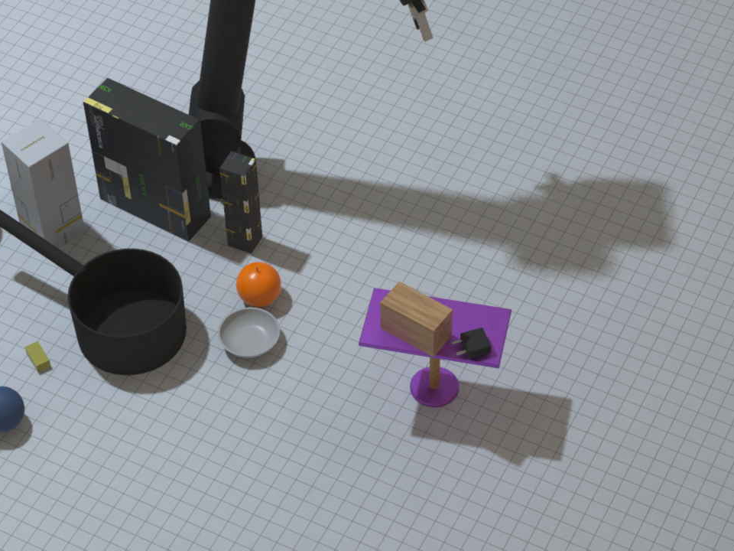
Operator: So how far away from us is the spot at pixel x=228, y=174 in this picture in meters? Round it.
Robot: 3
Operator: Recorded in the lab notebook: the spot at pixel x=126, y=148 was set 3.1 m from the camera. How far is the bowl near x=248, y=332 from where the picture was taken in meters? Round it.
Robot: 3.1
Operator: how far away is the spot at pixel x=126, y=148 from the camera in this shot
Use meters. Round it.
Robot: 3.1
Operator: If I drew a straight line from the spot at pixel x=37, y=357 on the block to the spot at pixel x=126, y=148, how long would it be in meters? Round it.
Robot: 0.4
